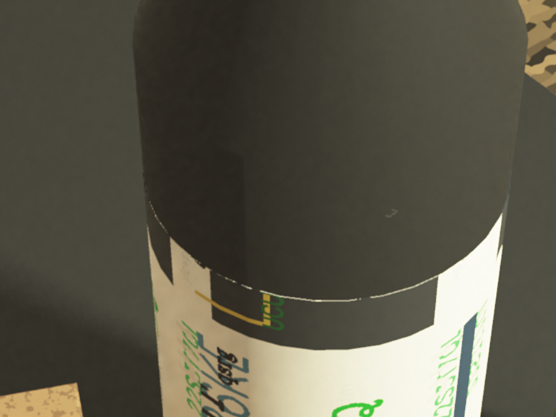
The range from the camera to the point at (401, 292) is 340 mm.
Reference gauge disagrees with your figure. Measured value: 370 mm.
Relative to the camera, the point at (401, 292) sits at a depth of 370 mm.
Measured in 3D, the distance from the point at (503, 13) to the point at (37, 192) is 296 mm.
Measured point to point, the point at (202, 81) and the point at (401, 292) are 65 mm apart.
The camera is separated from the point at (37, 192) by 615 mm.
